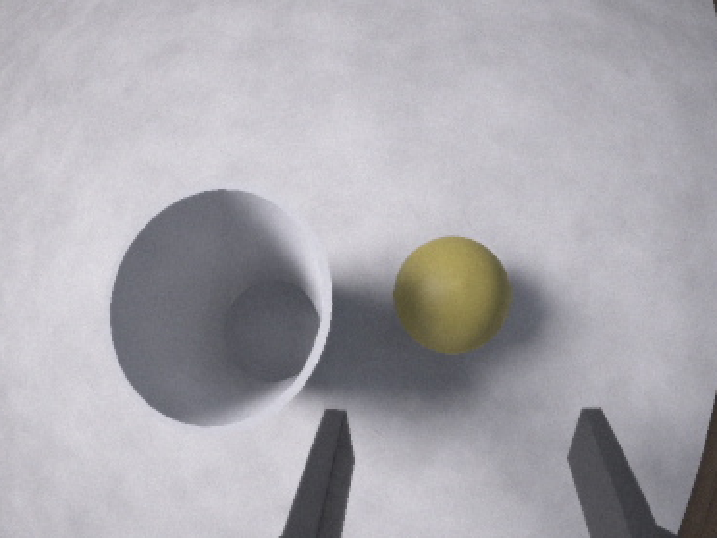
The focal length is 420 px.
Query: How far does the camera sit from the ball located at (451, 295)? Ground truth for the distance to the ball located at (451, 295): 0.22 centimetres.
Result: It looks closer to 17 centimetres, so I'd double-check that 0.22 centimetres.
